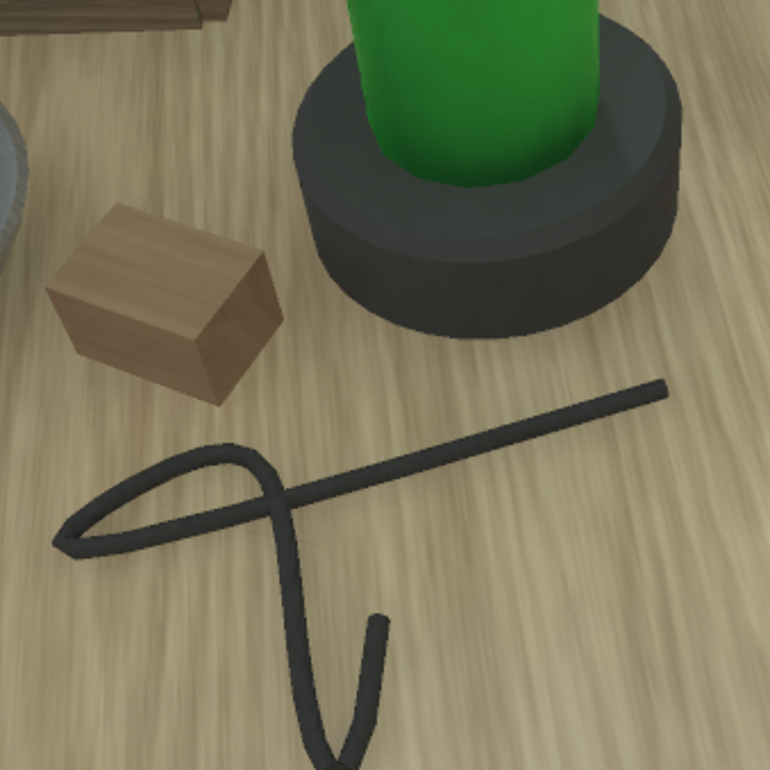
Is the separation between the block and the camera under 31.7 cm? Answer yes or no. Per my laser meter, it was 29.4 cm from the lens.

yes

